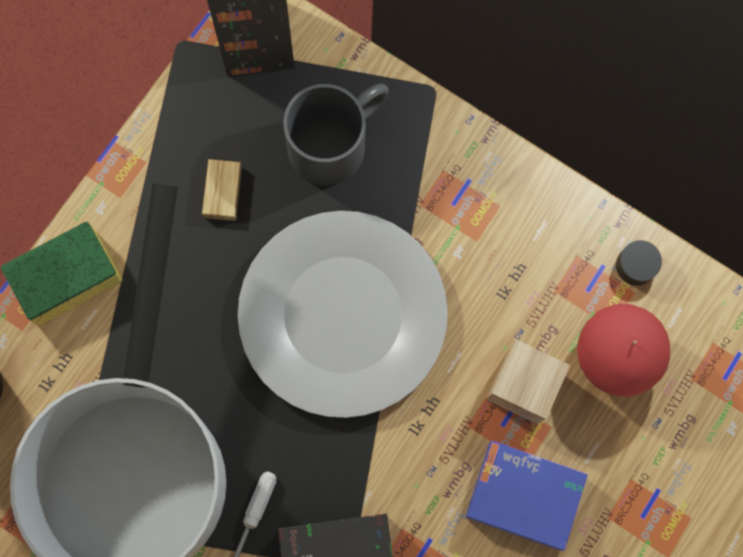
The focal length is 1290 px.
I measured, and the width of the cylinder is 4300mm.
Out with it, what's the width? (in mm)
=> Roughly 44mm. The 4300mm figure must have the wrong number or unit.
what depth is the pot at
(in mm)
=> 1158mm
